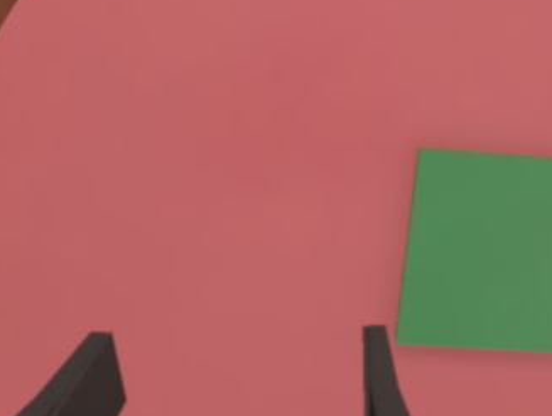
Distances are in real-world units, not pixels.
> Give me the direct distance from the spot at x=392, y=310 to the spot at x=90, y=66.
6 in
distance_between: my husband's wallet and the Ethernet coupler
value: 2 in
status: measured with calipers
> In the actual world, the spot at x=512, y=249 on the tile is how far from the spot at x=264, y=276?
4 in
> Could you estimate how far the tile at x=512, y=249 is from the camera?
8 in
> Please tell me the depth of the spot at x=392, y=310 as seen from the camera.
9 in
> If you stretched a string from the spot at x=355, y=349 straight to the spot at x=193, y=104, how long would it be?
5 in
